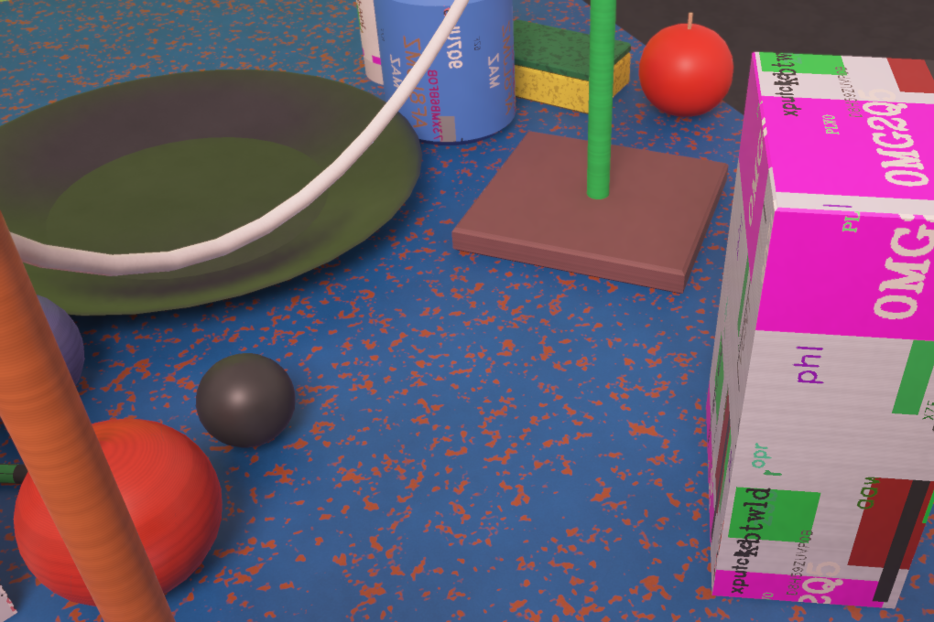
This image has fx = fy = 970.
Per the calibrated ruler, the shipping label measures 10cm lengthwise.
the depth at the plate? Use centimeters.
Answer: 57.9 centimeters or so.
